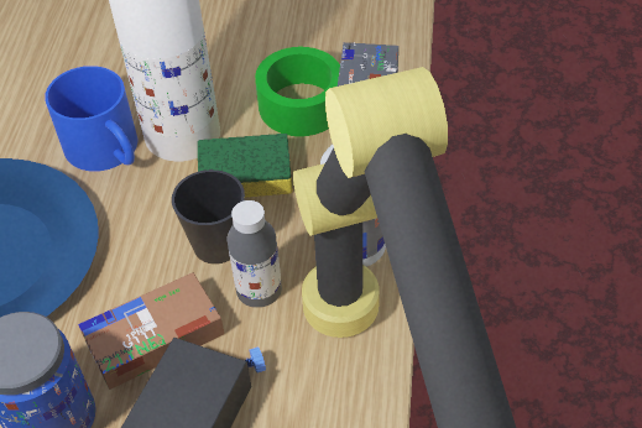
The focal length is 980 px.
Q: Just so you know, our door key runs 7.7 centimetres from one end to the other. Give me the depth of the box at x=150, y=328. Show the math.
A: Real size ≈ 12.0 cm
Opposite edges: (94, 356), (210, 301)
Size in pixels = √((210 − 94)² + (356 − 301)²) = 128 px
Depth = focal length × real size ÷ size in pixels = 980 × 12.0 ÷ 128 = 91.9 cm
